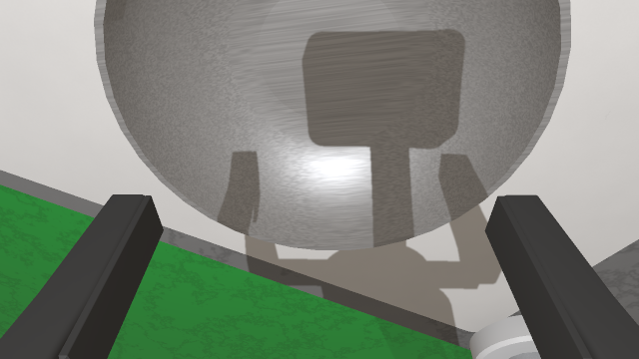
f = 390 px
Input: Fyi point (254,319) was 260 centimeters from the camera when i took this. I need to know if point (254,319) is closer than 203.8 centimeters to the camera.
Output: no
